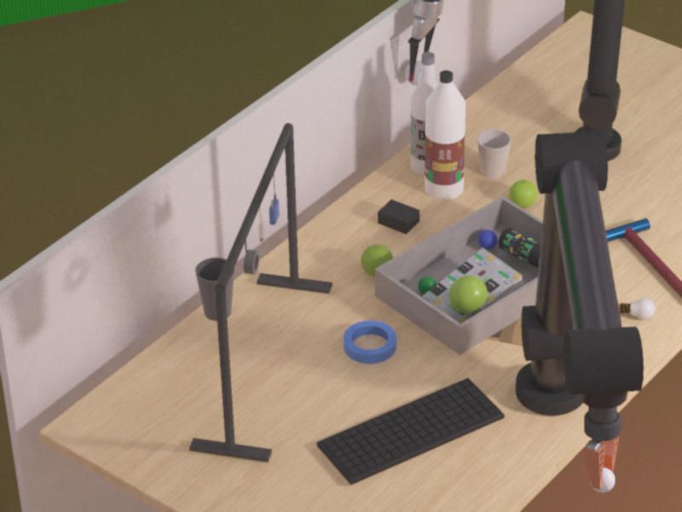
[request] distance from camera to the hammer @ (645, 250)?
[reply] 4.6 m
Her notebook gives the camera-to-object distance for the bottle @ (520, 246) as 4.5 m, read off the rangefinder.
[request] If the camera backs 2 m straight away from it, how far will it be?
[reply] 6.5 m
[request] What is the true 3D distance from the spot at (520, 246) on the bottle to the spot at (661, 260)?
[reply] 0.3 m
